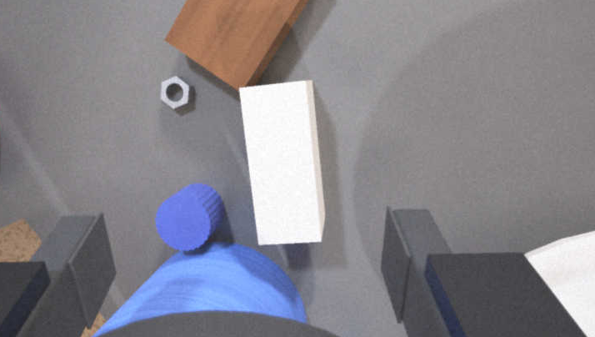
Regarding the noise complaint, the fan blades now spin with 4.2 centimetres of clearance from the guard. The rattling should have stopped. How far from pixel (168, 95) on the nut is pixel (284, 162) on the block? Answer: around 6.9 centimetres
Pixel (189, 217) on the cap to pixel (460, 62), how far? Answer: around 13.3 centimetres
